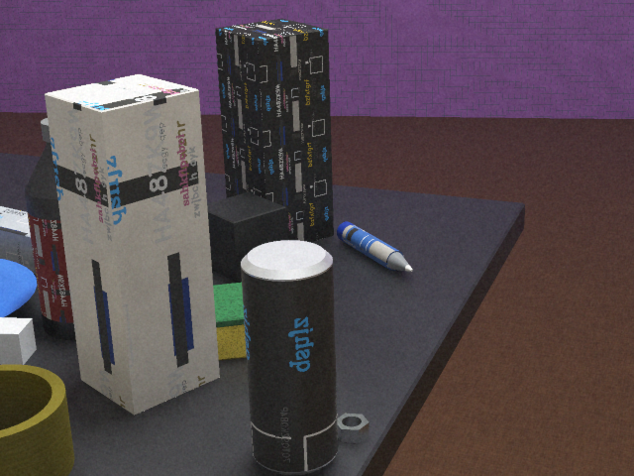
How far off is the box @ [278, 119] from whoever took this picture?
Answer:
92.2 centimetres
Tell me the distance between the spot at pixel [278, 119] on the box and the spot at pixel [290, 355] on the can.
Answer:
36.7 centimetres
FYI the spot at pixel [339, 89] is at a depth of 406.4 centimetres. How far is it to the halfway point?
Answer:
203.2 centimetres
